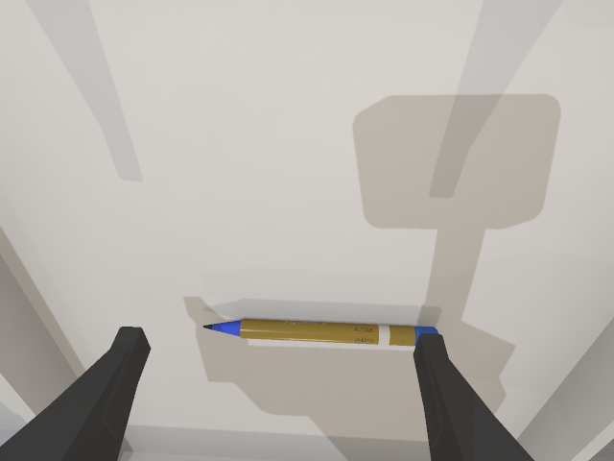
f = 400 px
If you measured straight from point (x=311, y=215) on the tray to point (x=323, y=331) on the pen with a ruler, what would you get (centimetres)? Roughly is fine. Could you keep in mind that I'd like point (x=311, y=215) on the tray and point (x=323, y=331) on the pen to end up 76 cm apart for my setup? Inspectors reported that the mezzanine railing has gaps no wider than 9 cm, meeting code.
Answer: approximately 5 cm
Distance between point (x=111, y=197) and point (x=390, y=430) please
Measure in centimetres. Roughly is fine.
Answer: approximately 19 cm
